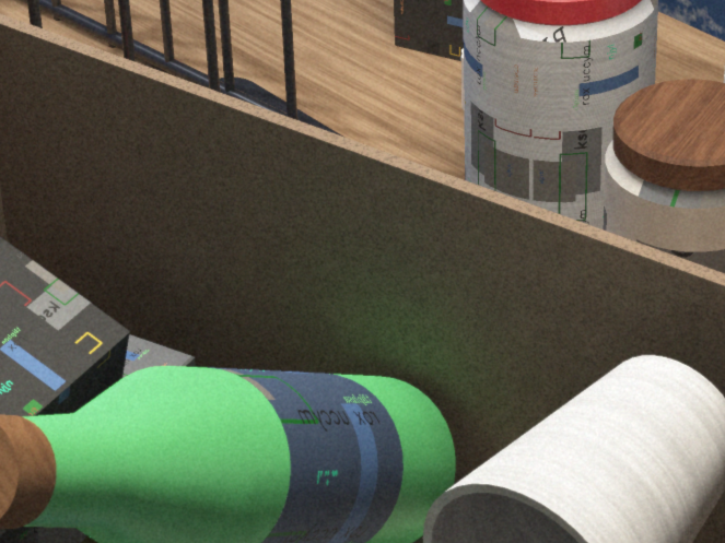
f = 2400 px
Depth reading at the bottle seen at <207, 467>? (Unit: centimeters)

68 centimeters

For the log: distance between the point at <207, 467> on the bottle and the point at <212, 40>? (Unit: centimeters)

49 centimeters

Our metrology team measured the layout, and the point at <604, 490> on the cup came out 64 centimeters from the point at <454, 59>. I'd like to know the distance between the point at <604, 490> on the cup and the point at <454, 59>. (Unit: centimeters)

64 centimeters

